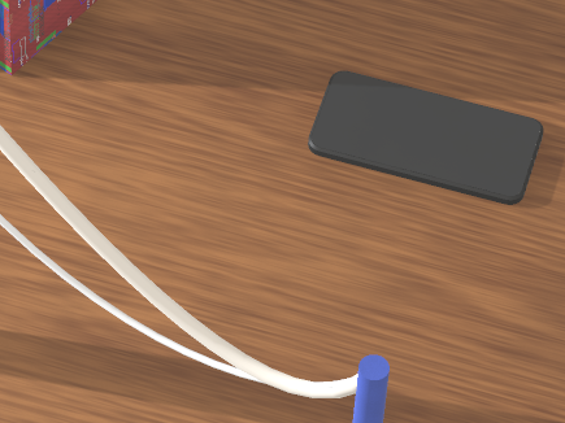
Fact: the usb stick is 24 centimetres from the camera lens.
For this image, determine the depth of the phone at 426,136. 211 centimetres
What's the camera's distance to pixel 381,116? 212 centimetres
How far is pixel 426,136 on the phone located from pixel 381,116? 3 centimetres
